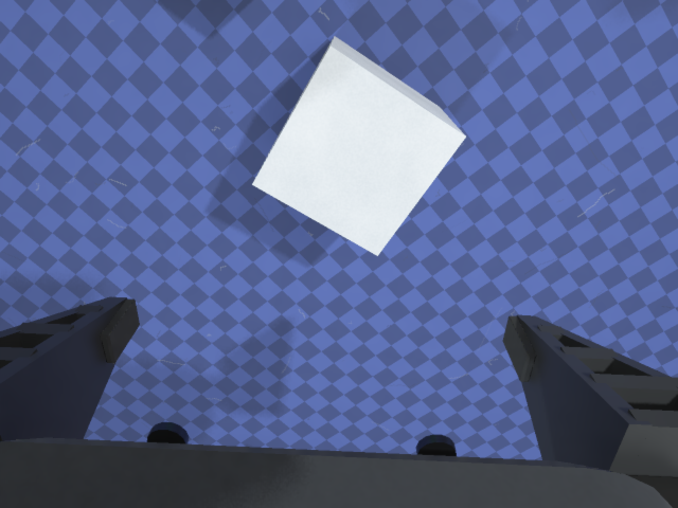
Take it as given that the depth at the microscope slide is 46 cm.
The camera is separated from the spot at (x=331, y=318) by 25 cm.
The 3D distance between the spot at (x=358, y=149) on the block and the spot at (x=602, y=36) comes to 11 cm.
